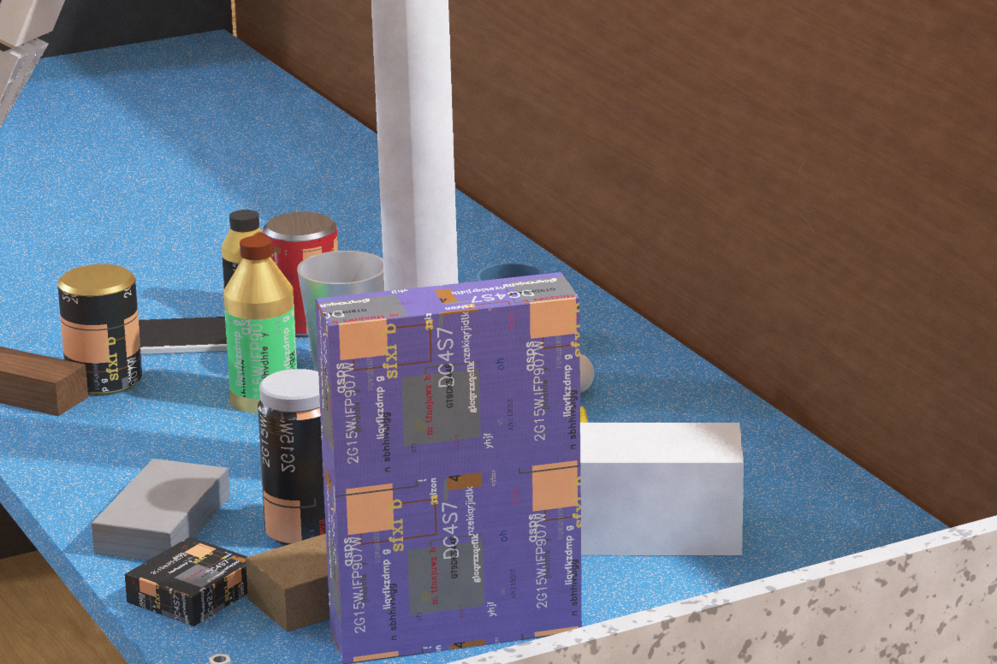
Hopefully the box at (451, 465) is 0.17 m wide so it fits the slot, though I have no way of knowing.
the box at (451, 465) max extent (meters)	0.3
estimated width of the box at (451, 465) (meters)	0.2
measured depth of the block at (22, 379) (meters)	2.73
